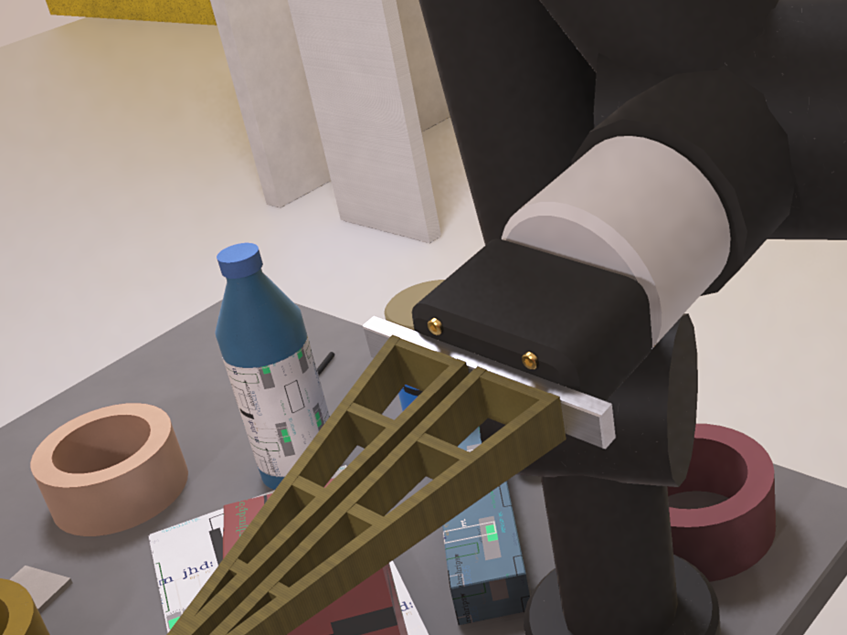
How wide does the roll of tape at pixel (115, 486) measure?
The roll of tape at pixel (115, 486): about 10.4 cm.
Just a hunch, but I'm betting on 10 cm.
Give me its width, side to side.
Probably around 10.4 cm.
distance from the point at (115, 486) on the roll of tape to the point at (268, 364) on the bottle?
It comes to 15.4 cm.
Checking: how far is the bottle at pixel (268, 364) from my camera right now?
Roughly 82.4 cm from the viewpoint.
